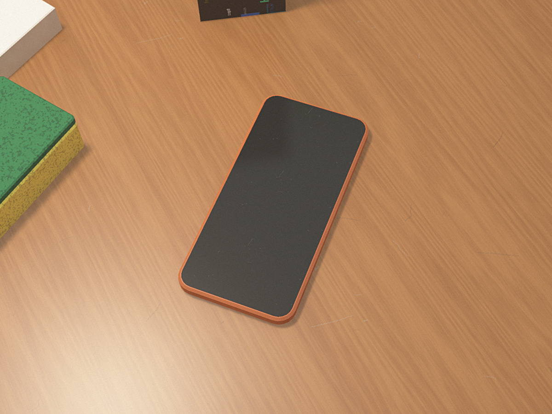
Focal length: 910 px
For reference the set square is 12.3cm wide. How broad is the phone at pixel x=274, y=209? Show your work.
Distance ≈ 55.7 cm
Endpoints: (222, 184), (330, 229)
Size in pixels = √((330 − 222)² + (229 − 184)²) = 117 px
Physical size = distance × size in pixels / focal length = 55.7 × 117 / 910 = 7.2 cm
